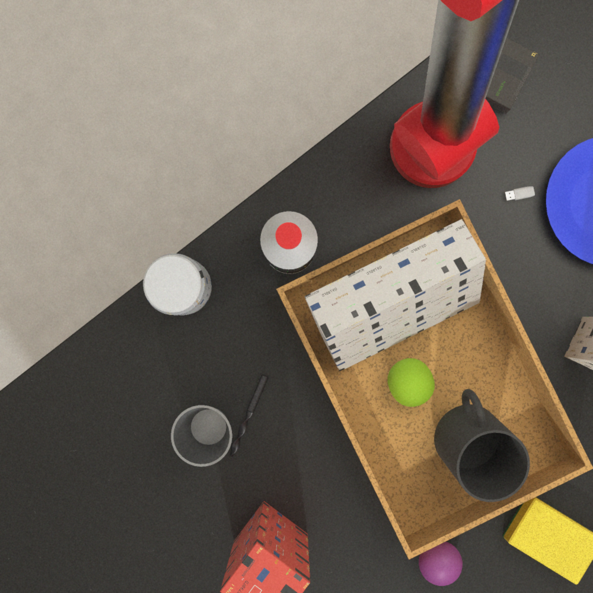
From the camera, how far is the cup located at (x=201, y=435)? The depth is 116.5 cm.
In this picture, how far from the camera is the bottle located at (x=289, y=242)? I'd estimate 98.3 cm.
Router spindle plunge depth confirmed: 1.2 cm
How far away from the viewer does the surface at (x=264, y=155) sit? It's 212.2 cm away.
